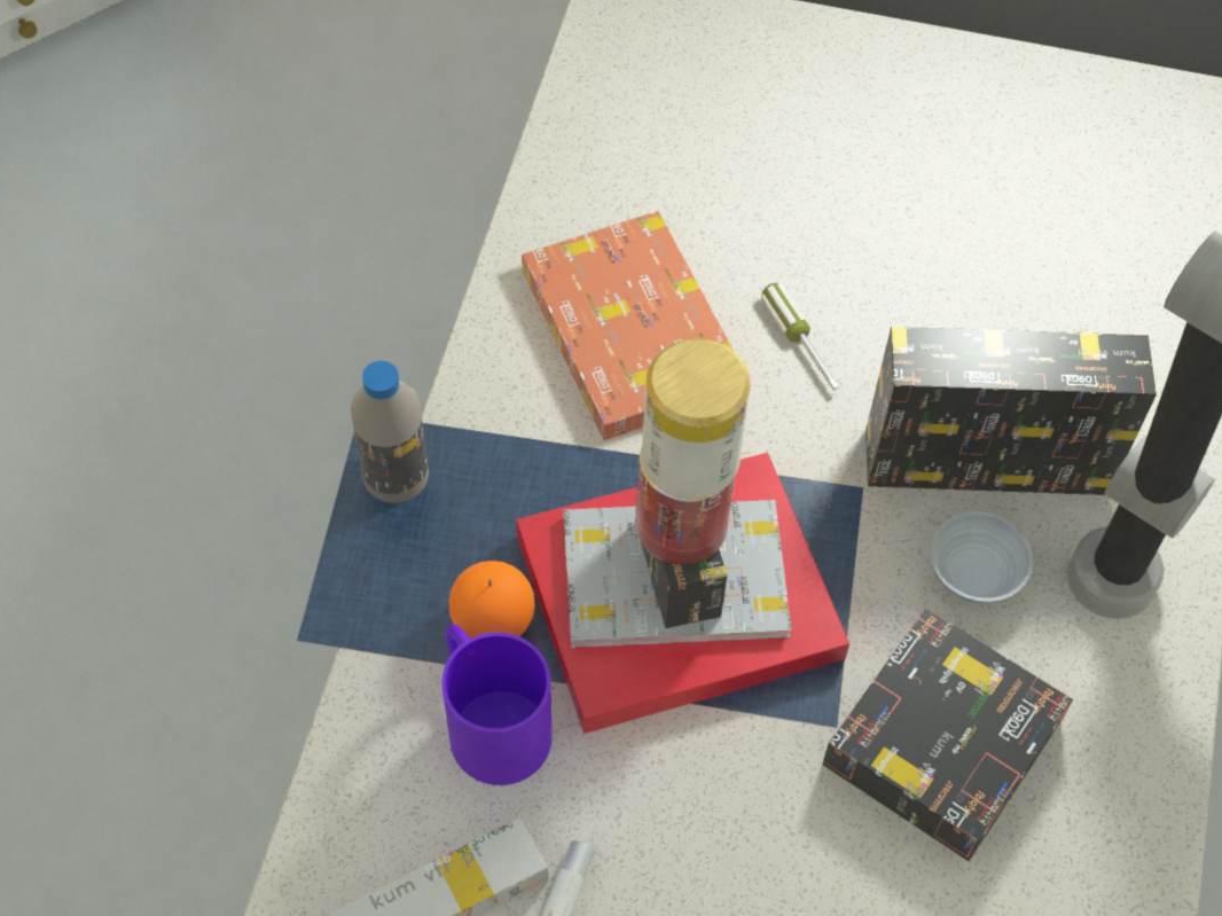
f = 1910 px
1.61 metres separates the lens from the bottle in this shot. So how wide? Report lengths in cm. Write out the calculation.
Depth = 161.0 cm (given)
Edge pixels: (355, 436), (422, 426)
Apparent span = √((422 - 355)² + (436 - 426)²) = 68 px
Actual span = depth × apparent span / focal length = 161.0 × 68 / 1910 = 5.7 cm
